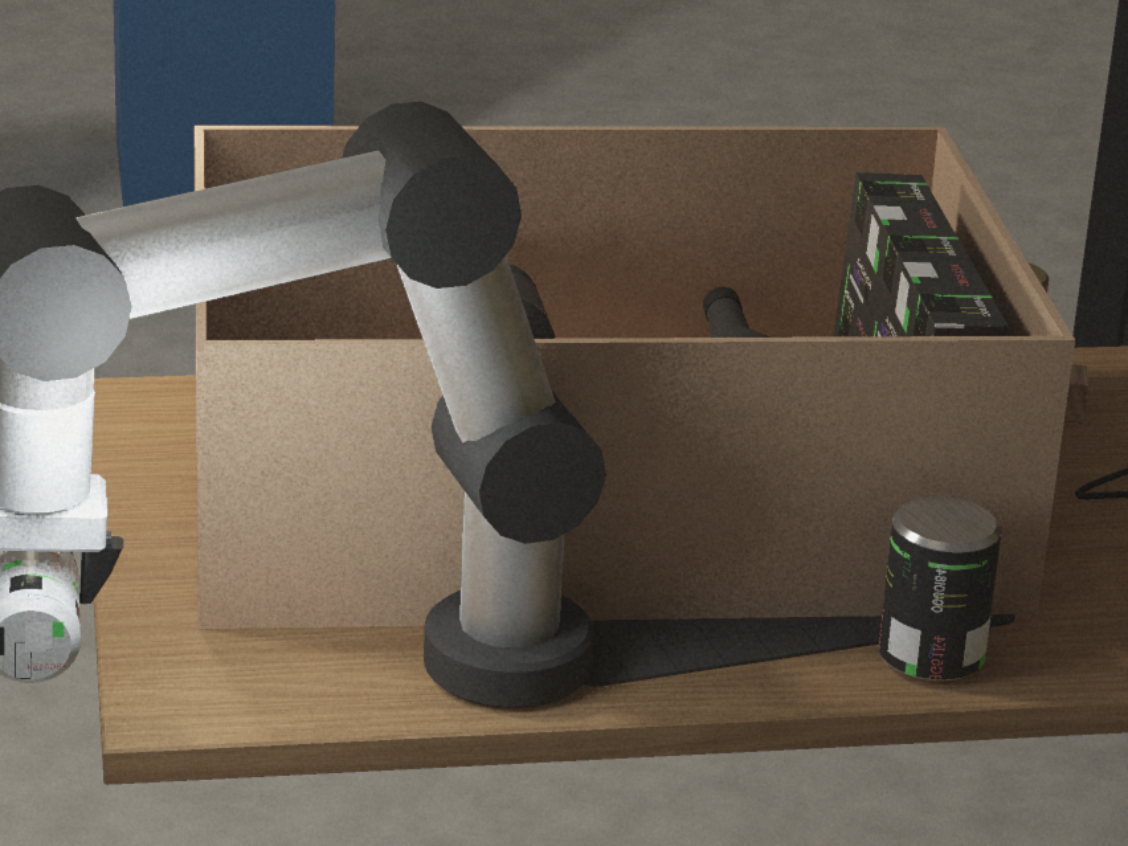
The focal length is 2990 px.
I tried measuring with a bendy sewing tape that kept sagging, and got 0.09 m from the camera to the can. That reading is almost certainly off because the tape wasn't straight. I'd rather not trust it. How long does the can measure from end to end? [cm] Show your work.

Distance ≈ 205.2 cm
Opposite edges: (927, 681), (950, 499)
Size in pixels = √((950 - 927)² + (681 - 499)²) = 183 px
Real size = distance · size in pixels / focal length = 205.2 · 183 / 2990 = 12.6 cm
